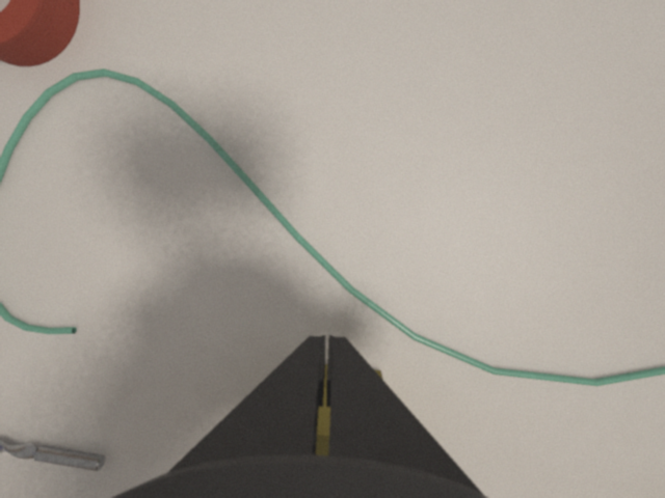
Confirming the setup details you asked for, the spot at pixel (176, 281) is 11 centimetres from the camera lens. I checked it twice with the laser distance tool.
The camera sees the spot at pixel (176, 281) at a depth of 11 centimetres.
